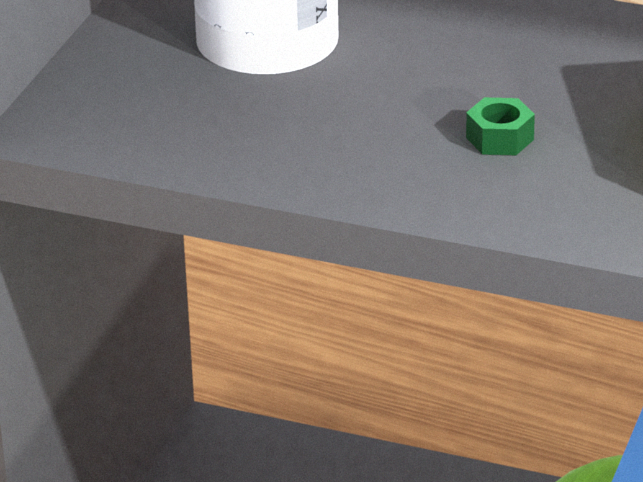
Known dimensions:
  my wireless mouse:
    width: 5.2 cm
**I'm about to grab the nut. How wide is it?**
Roughly 2.2 cm

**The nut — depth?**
Roughly 82.3 cm

